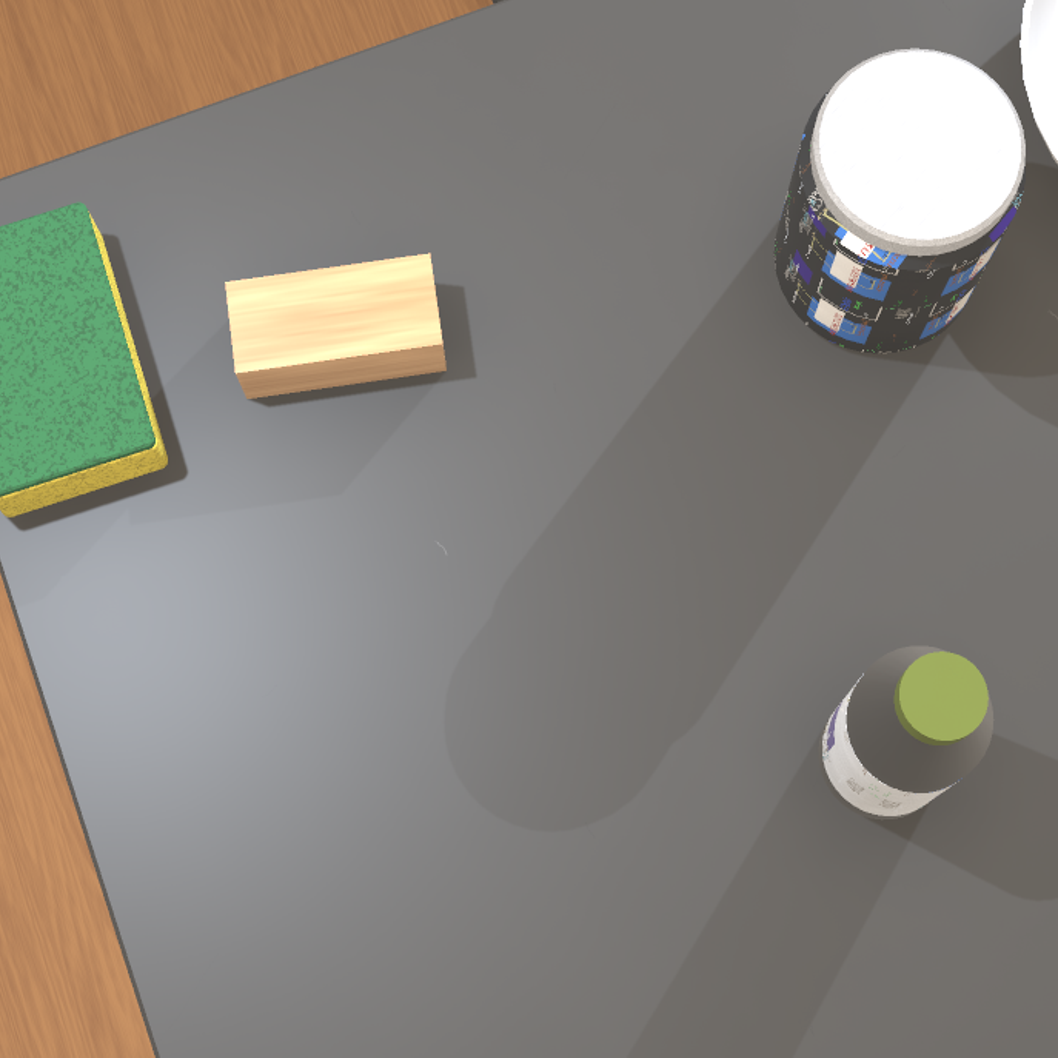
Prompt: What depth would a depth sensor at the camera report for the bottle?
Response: ~84.2 cm

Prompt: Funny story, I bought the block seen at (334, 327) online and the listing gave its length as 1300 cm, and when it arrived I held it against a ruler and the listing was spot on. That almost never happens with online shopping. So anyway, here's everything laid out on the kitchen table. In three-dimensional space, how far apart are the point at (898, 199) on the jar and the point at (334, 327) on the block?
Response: ~23.8 cm

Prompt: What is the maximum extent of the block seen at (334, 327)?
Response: 1300 cm can't be right. It looks like about 8.4 cm.

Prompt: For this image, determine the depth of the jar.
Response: ~90.6 cm

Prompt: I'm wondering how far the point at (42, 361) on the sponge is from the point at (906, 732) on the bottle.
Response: ~38 cm

